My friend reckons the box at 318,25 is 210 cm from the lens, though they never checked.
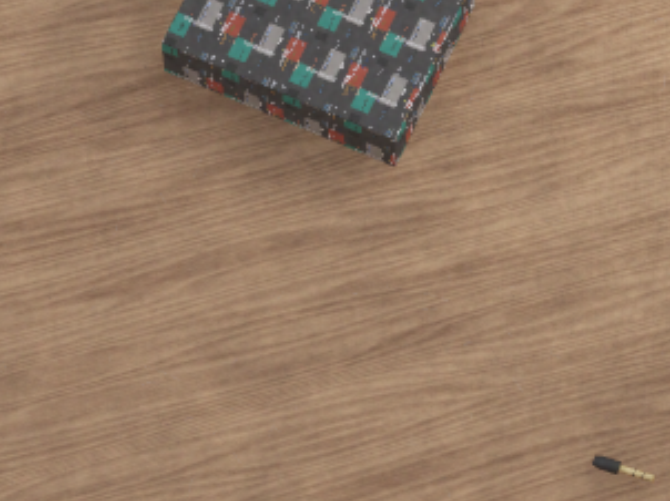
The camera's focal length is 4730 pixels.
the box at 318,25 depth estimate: 390 cm.
